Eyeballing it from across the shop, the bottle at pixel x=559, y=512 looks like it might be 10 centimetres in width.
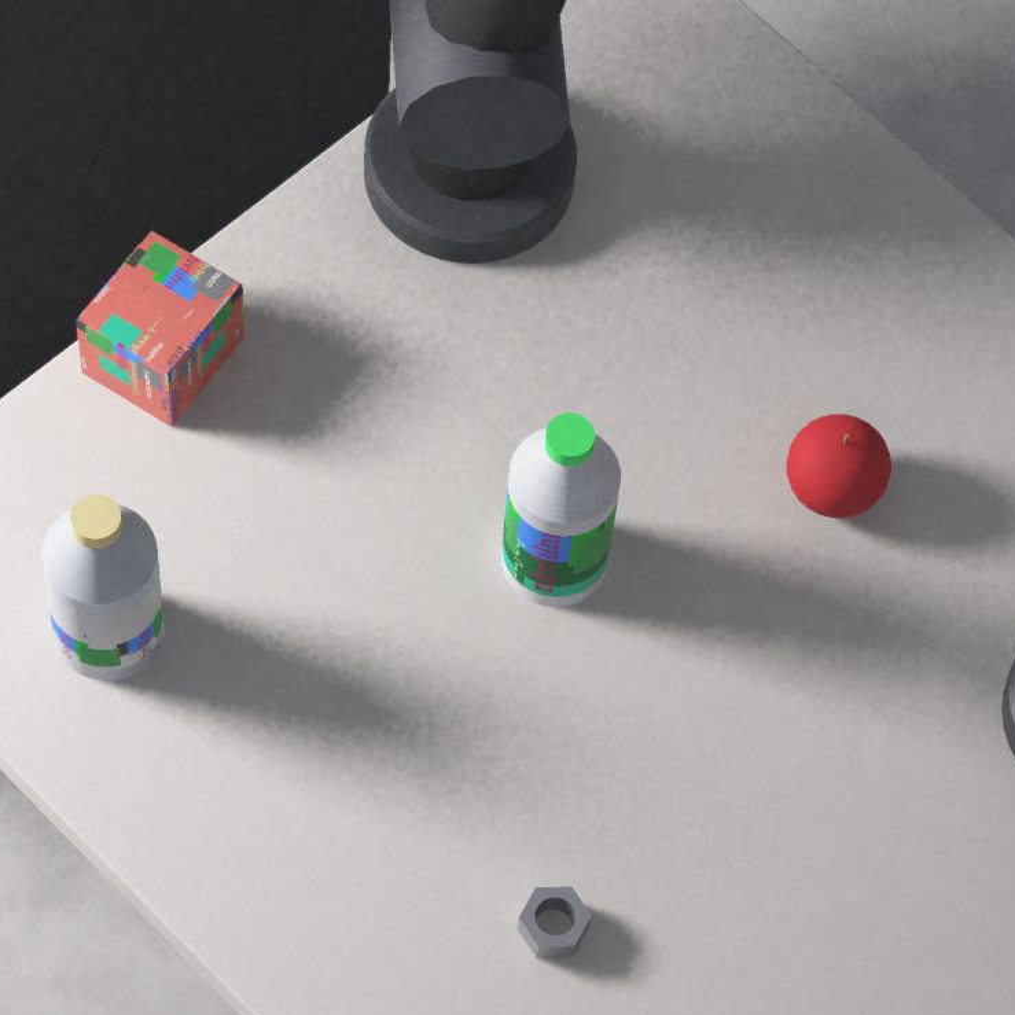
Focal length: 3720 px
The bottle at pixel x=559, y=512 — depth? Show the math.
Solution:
Actual span ≈ 6.8 cm
Edges: (505, 503), (614, 516)
Span in the image = √((614 - 505)² + (516 - 503)²) = 110 px
Depth = focal length × actual span / span in the image = 3720 × 6.8 / 110 = 230.0 cm
